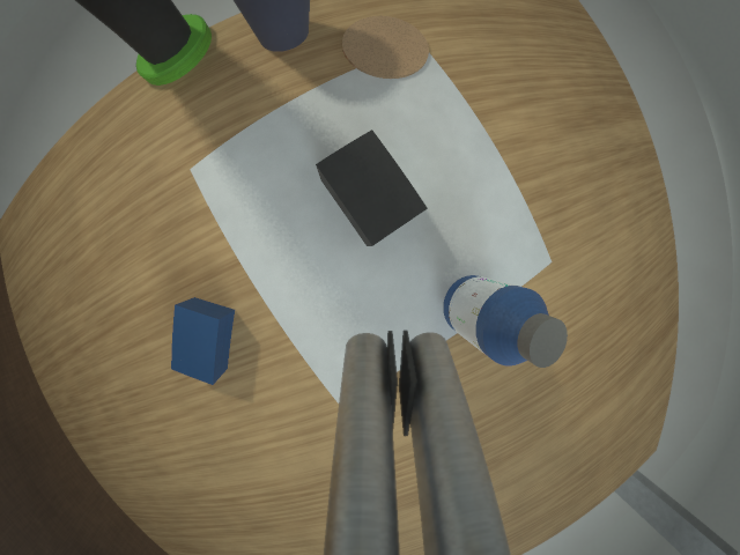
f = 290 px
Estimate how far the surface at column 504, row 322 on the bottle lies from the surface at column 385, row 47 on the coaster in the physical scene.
10 inches.
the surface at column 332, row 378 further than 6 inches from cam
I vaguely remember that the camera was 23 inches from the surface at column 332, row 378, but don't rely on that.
Yes.
